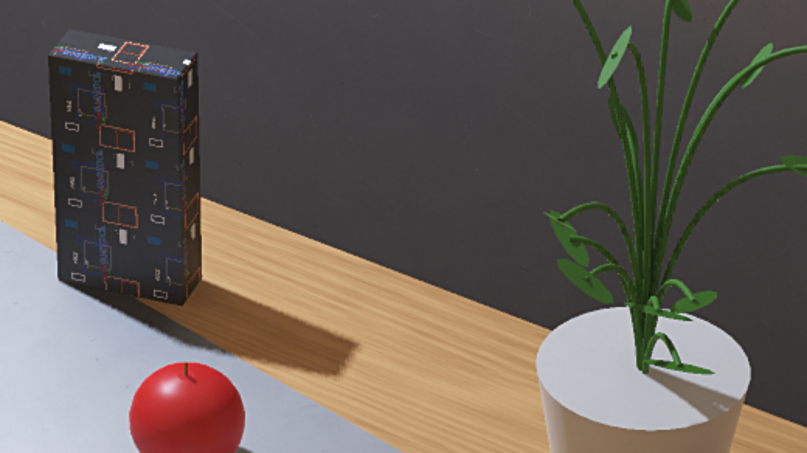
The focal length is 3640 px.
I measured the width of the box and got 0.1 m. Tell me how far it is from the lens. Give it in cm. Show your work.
Actual size = 10.0 cm (given)
Edges: (53, 168), (199, 166)
Size in the image = √((199 − 53)² + (168 − 166)²) = 146 px
Depth = focal length × actual size ÷ size in the image = 3640 × 10.0 ÷ 146 = 249.3 cm
